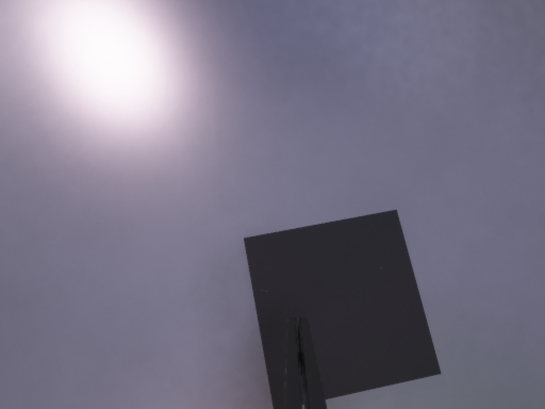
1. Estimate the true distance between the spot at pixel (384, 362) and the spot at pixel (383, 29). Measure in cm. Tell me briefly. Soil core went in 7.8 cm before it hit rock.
Looks like 21.2 cm.
